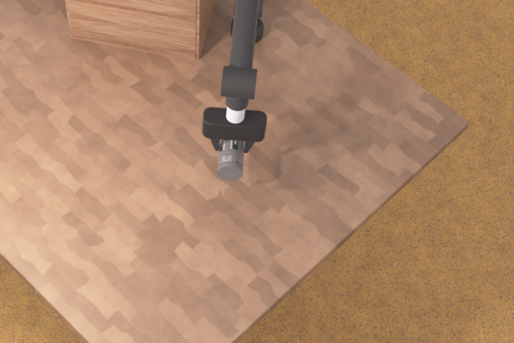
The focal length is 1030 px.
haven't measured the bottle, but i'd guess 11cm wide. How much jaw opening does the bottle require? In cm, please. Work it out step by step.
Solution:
Distance from the camera: about 250.5 cm
Edge pixels: (218, 159), (243, 161)
Apparent size = sqrt((243 - 218)^2 + (161 - 159)^2) = 25 px
Actual size = distance from the camera * apparent size / focal length = 250.5 * 25 / 1030 = 6.1 cm
